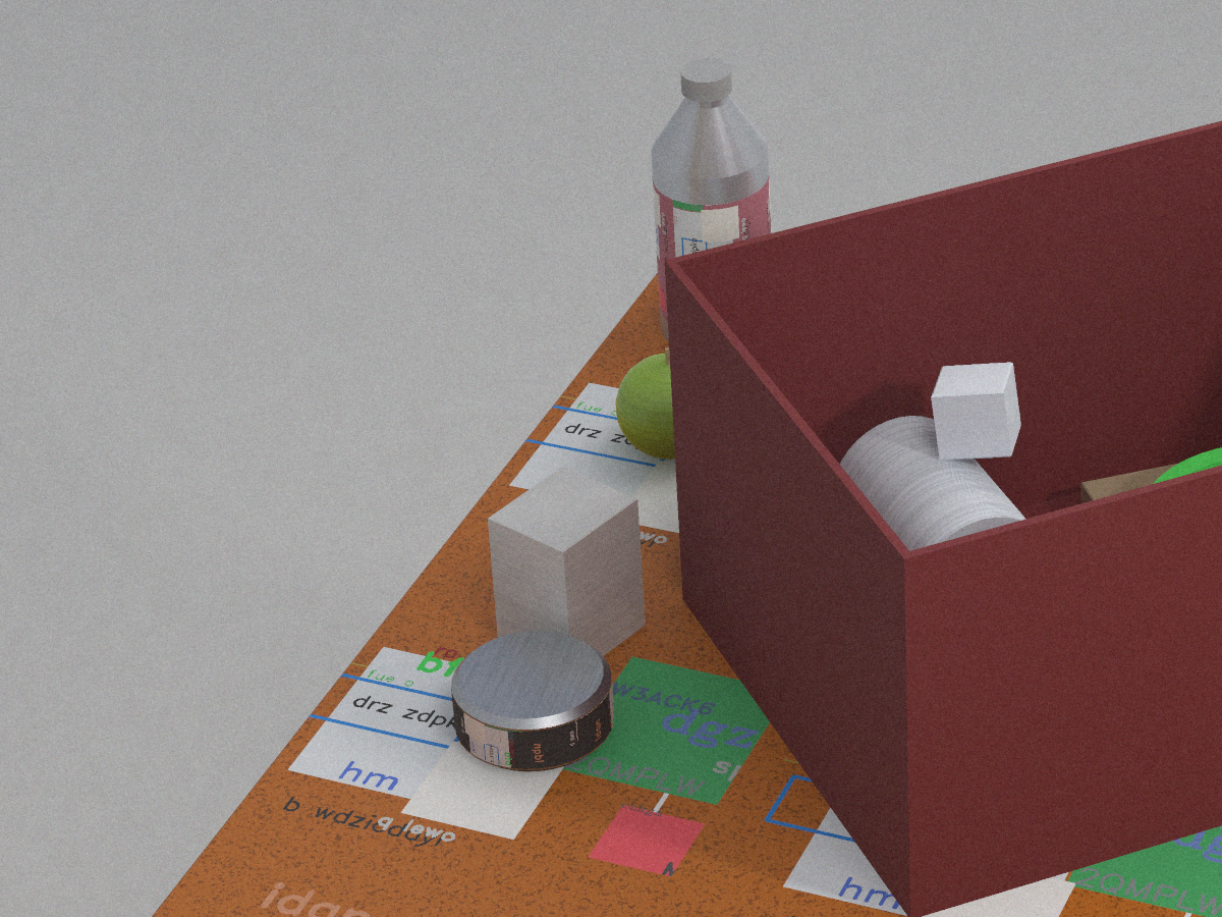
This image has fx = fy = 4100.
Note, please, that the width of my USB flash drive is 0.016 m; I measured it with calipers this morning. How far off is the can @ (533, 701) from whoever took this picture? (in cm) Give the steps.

Physical size ≈ 8.3 cm
Edge pixels: (453, 706), (612, 695)
Size in pixels = √((612 − 453)² + (706 − 695)²) = 159 px
Depth = focal length × physical size ÷ size in pixels = 4100 × 8.3 ÷ 159 = 214.0 cm
